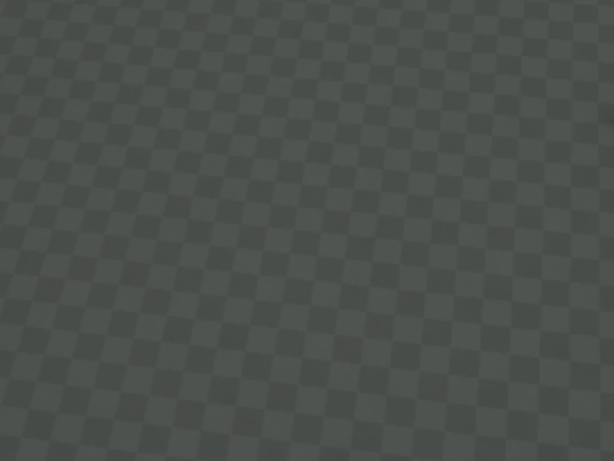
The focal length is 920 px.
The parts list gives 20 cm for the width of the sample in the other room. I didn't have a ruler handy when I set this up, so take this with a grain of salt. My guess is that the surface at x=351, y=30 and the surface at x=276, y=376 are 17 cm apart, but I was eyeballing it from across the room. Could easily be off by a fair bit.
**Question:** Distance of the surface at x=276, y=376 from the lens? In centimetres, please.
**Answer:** 30

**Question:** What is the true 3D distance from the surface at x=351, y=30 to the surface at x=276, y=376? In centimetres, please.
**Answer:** 14.9

